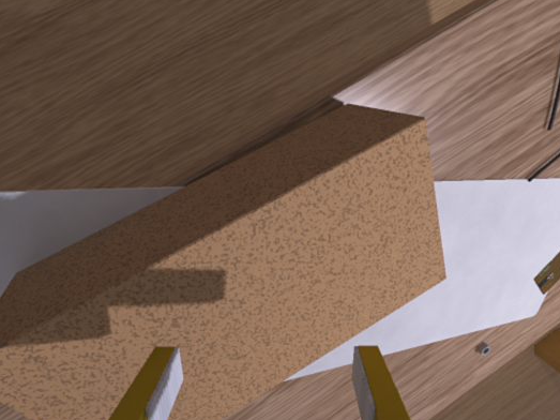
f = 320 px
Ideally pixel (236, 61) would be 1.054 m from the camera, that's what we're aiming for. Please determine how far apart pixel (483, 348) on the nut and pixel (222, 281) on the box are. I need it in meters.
0.448
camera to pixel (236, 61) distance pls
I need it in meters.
0.802
